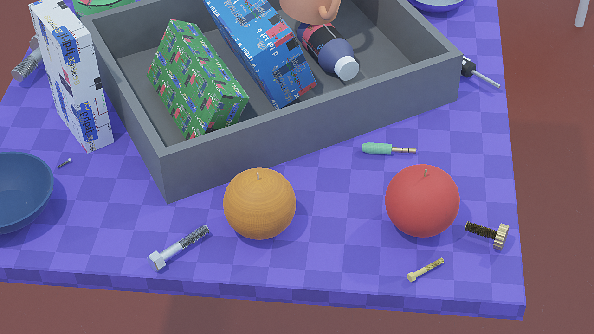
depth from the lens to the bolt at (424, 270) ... 956 mm
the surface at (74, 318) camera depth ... 2069 mm
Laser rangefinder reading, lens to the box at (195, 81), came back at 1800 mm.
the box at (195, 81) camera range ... 1800 mm
